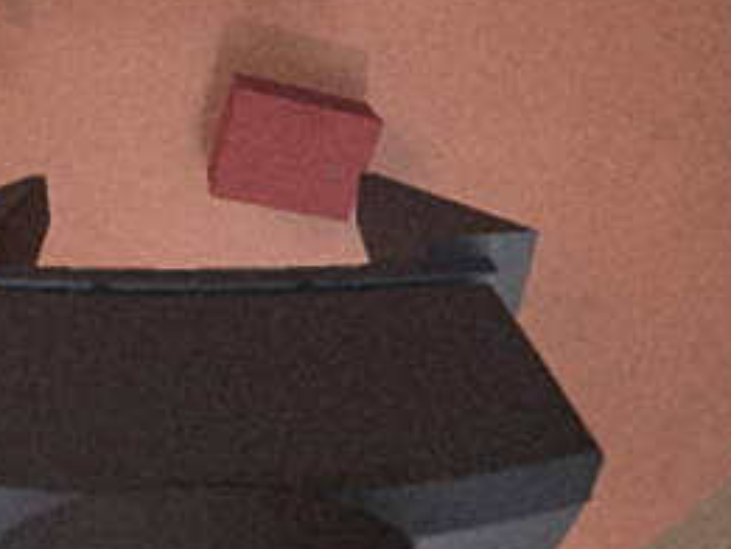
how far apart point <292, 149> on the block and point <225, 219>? Approximately 4.2 centimeters.
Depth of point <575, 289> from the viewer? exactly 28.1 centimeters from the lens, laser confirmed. 28.1 centimeters.
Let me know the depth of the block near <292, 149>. Approximately 18.3 centimeters.
